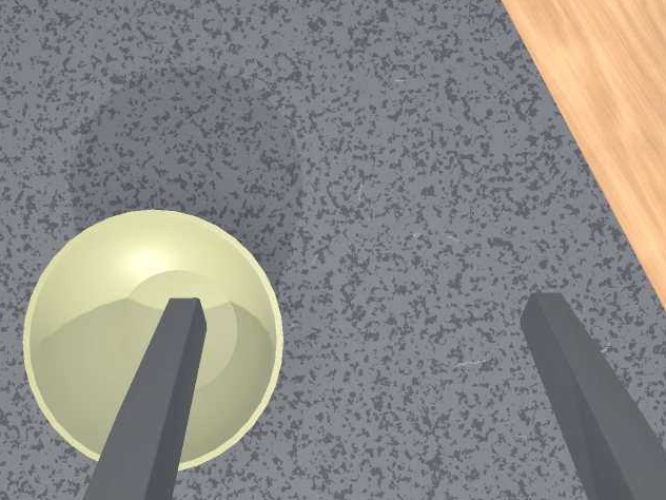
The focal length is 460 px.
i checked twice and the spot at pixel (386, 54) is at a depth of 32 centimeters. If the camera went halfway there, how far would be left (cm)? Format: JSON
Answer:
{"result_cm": 16}
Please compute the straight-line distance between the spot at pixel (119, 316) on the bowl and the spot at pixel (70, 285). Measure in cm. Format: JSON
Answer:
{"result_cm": 3.9}
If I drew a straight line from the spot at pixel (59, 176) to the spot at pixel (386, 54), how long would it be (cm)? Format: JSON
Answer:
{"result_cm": 24.3}
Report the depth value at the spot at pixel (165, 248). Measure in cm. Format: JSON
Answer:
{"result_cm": 30.3}
